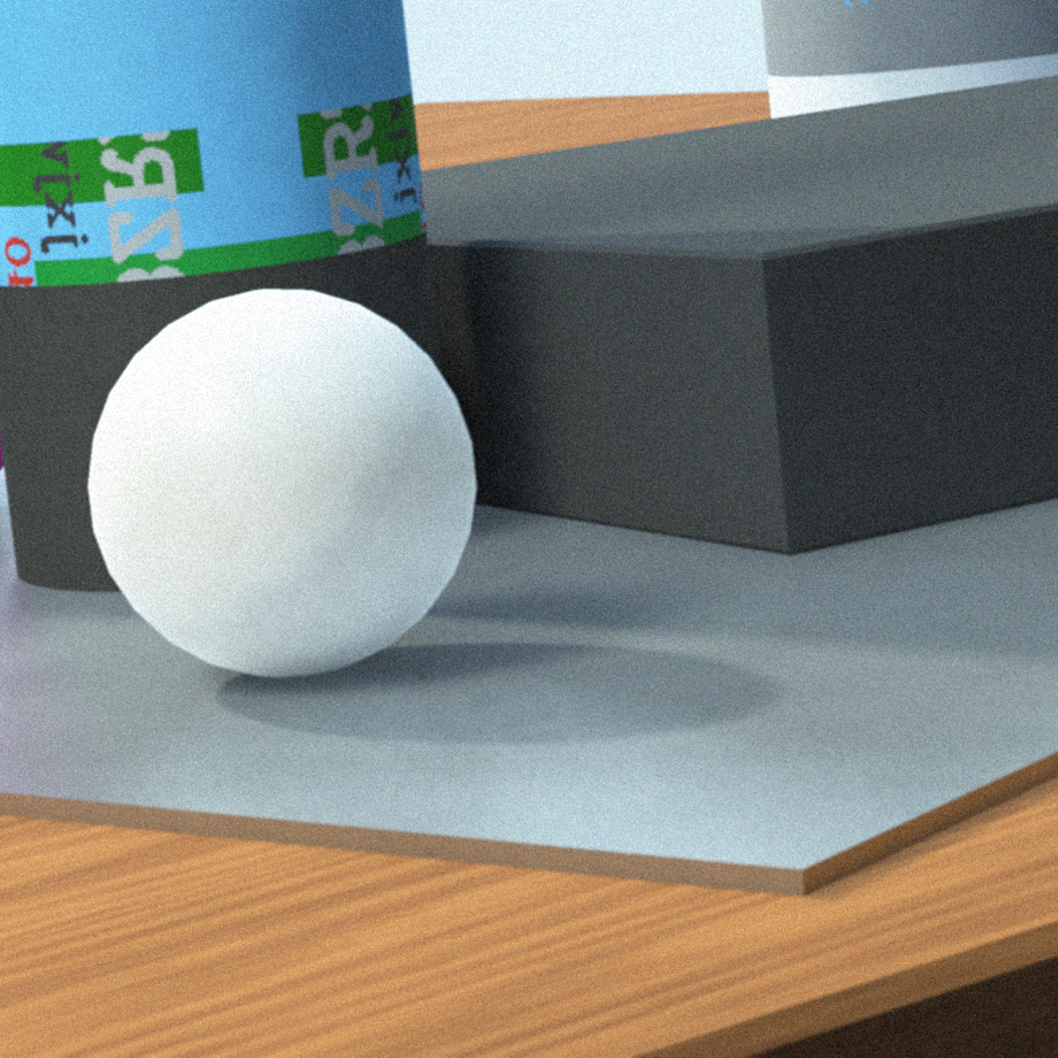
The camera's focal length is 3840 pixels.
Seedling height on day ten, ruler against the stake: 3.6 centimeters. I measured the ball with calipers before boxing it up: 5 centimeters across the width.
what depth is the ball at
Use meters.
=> 0.482 meters
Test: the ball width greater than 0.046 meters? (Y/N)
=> Y
